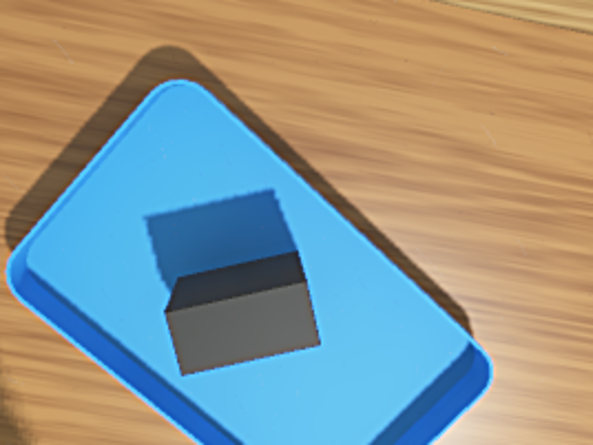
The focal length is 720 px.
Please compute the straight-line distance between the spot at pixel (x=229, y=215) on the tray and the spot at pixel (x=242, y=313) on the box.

approx. 3.5 inches

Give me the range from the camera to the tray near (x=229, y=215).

approx. 18.2 inches

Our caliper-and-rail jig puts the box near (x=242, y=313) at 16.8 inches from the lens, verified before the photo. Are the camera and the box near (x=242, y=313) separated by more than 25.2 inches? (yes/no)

no

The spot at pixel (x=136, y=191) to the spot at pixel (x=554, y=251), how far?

approx. 11.8 inches

